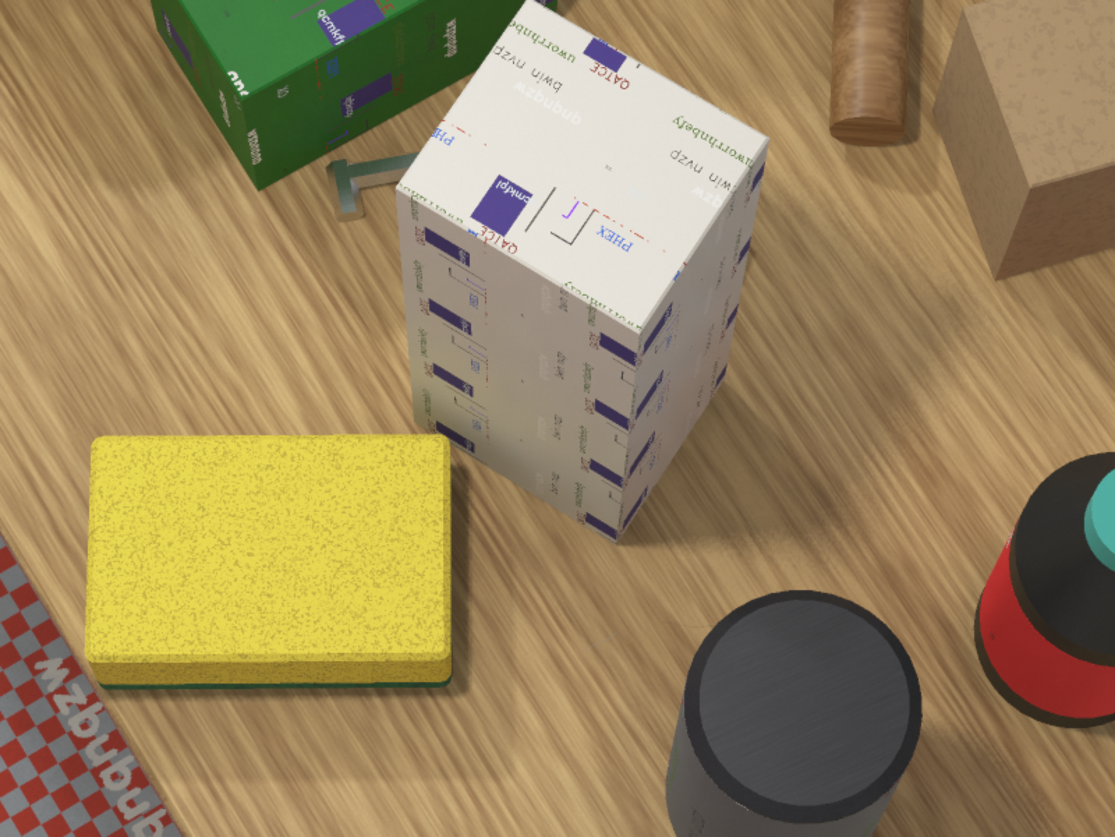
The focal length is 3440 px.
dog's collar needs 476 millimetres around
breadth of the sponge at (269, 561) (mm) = 78
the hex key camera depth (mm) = 1115
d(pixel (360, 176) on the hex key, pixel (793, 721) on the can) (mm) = 268
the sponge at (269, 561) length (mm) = 110
